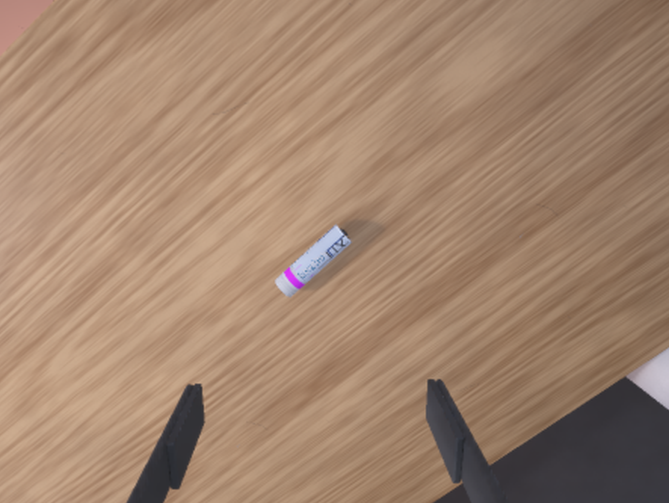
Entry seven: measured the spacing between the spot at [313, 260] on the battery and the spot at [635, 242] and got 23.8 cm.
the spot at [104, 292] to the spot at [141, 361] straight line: 6 cm
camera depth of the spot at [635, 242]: 33.3 cm
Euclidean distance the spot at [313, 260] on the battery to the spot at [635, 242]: 23.8 cm
